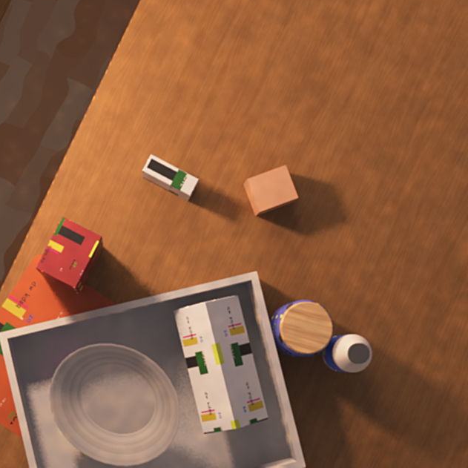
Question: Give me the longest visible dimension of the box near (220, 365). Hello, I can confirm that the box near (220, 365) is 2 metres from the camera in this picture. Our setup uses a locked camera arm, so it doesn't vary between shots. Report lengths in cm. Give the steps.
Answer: Distance from the camera ≈ 200.0 cm (given)
Opposite edges: (205, 301), (236, 428)
Apparent span = √((236 - 205)² + (428 - 301)²) = 131 px
Focal length ≈ 1310 px
Actual span = distance from the camera × apparent span / focal length = 200.0 × 131 / 1310 = 20.0 cm
